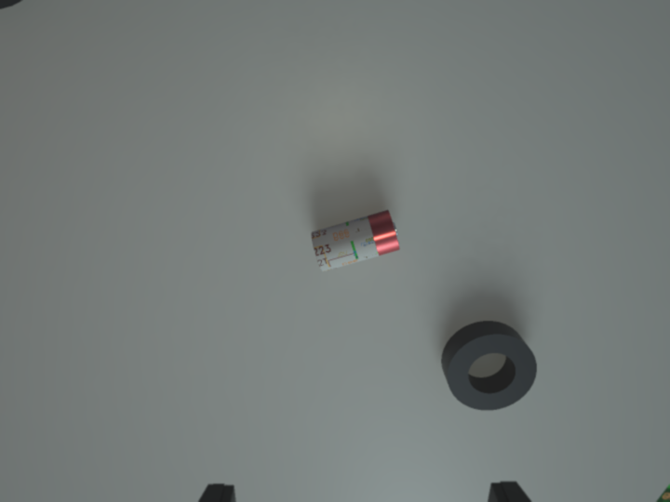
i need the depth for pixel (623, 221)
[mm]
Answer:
298
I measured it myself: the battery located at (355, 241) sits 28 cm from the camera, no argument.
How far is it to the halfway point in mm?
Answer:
140
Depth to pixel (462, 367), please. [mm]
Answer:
317
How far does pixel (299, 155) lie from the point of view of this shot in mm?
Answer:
289
